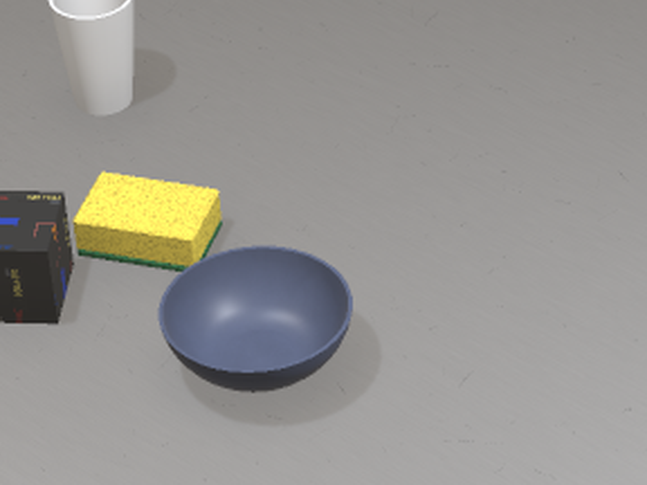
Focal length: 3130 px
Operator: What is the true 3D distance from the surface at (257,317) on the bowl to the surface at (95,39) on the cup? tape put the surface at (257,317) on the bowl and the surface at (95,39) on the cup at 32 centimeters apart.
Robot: 32 centimeters
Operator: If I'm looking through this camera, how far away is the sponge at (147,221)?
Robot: roughly 253 centimeters
